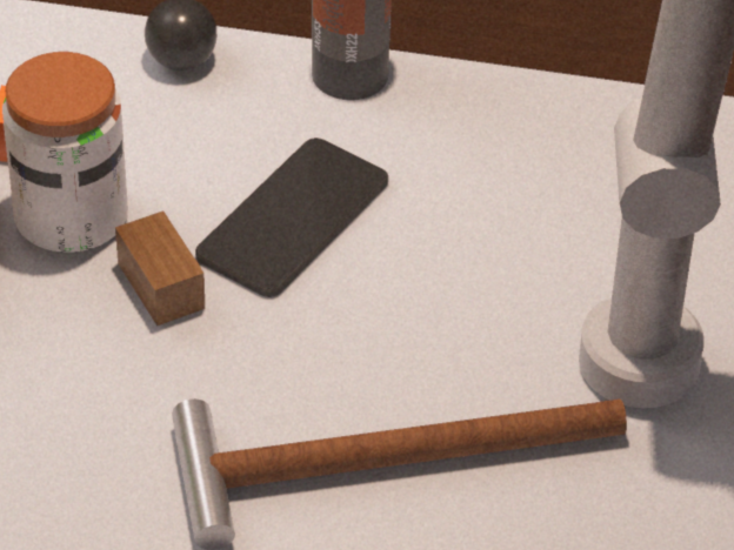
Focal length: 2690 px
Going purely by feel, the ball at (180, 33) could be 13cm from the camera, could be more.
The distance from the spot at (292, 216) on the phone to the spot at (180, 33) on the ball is 18cm.
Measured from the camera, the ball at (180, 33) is 205cm away.
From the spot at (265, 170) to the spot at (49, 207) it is 18cm.
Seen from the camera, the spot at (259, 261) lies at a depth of 194cm.
